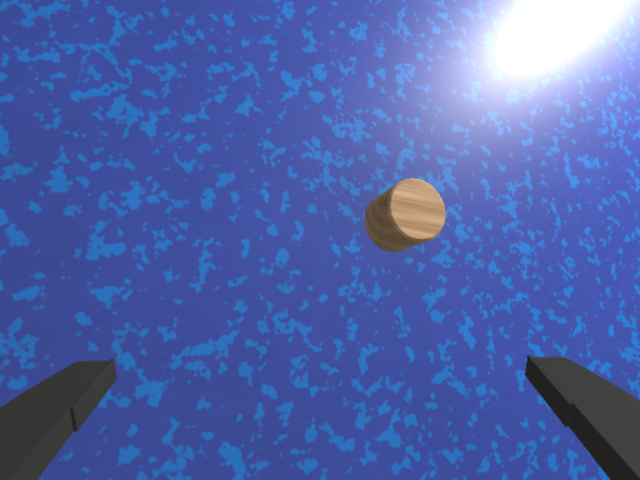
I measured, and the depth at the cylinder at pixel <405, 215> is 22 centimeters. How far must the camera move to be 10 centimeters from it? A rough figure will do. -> 12 centimeters
